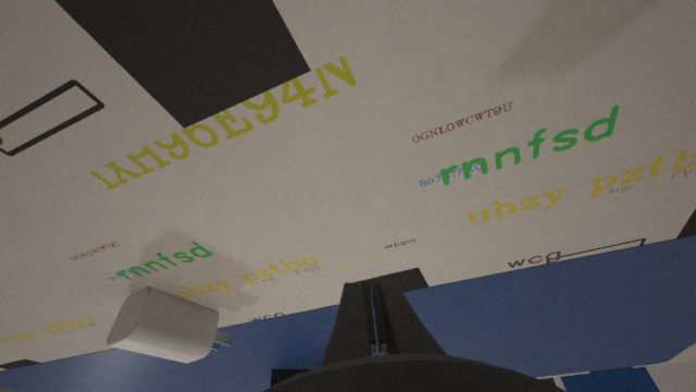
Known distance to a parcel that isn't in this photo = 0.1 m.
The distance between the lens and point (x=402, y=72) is 0.08 m.
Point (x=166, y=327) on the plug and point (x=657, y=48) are 0.22 m apart.
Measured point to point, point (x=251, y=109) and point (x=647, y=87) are 0.11 m apart.
